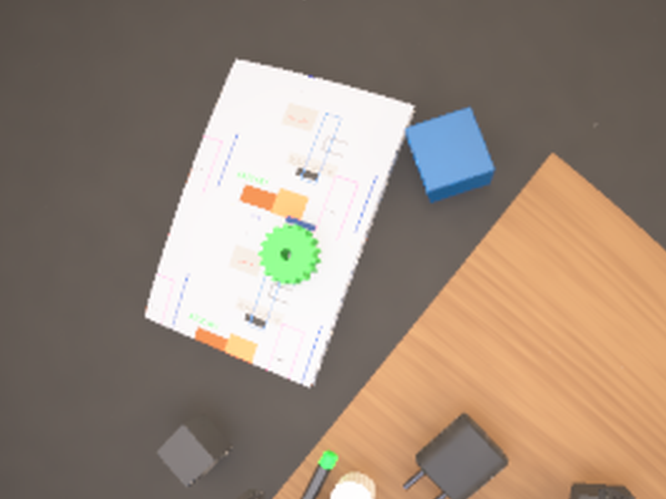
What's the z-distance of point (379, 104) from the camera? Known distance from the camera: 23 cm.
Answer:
23 cm
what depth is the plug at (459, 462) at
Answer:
20.4 cm
